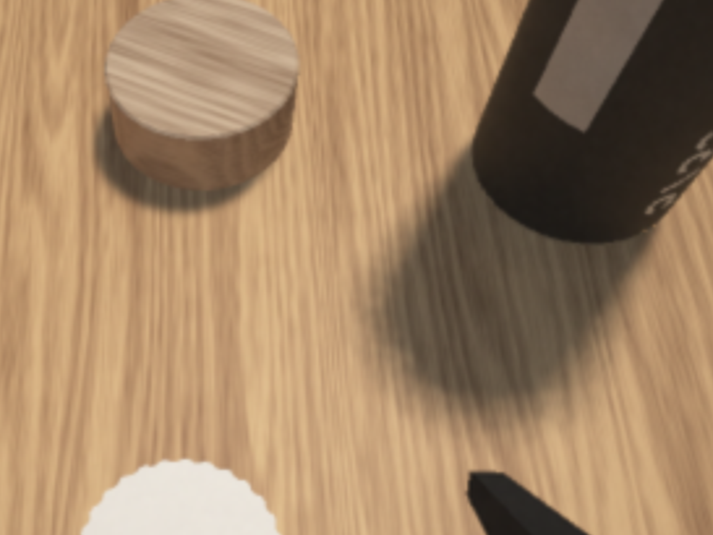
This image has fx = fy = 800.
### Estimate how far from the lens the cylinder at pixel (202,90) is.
The cylinder at pixel (202,90) sits about 21.1cm away.

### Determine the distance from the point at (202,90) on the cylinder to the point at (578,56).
They're about 8.8cm apart.

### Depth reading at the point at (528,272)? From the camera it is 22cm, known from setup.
No need to estimate: it's 22cm.

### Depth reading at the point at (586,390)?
The depth is 20.4cm.

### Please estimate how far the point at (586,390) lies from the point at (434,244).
It comes to 5.2cm.

